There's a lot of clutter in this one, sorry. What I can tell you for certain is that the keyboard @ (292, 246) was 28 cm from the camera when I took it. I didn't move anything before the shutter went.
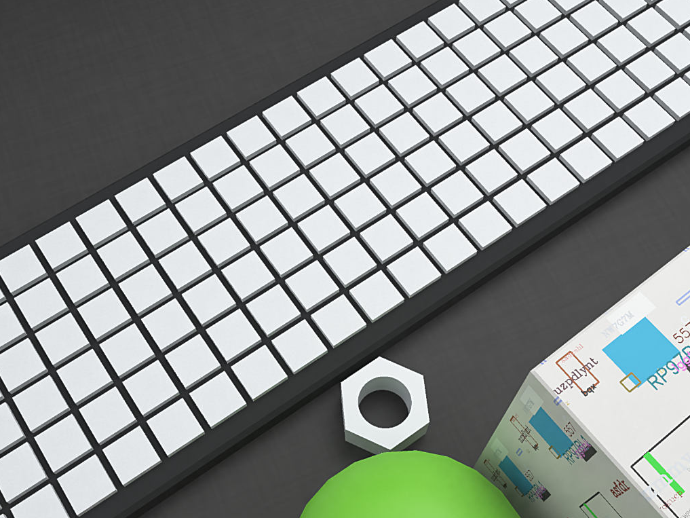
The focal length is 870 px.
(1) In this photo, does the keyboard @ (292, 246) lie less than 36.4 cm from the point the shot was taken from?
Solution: yes
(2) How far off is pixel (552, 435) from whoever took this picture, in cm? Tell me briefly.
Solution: Depth: 18.9 cm.
